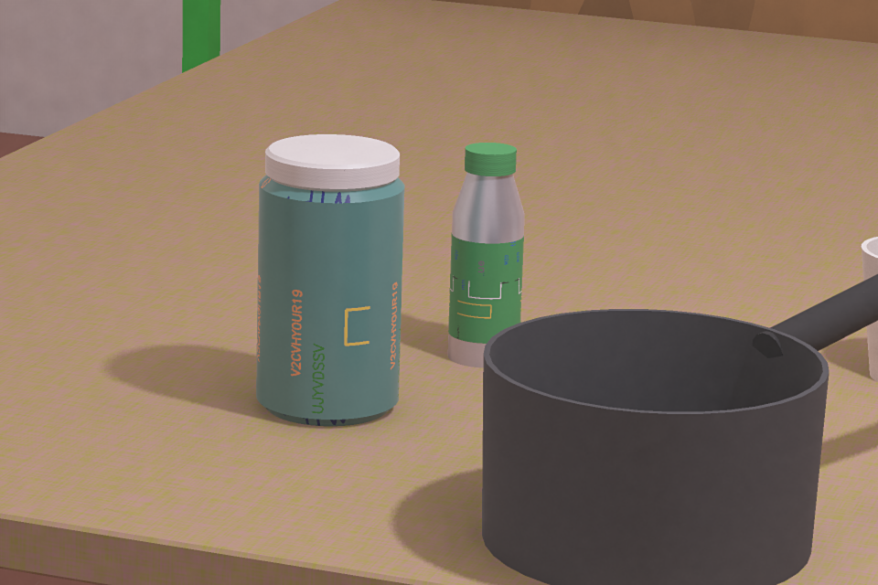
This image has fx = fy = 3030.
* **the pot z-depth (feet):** 4.7
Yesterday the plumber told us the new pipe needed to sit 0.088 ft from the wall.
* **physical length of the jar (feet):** 0.5
